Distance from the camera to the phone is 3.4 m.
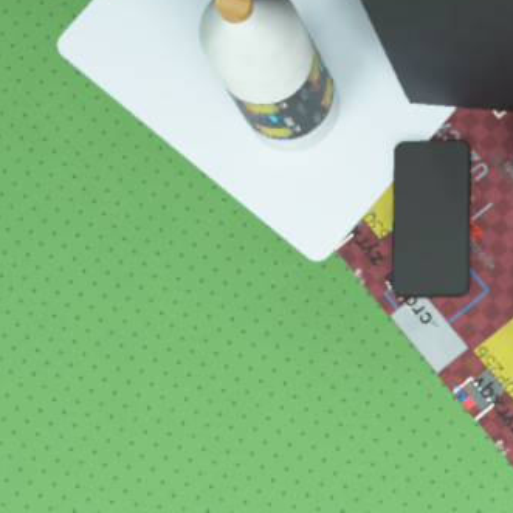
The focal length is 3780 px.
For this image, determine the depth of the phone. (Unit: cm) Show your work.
Depth ≈ 340.0 cm (given)
There's nothing to calculate: the depth is 340.0 cm.
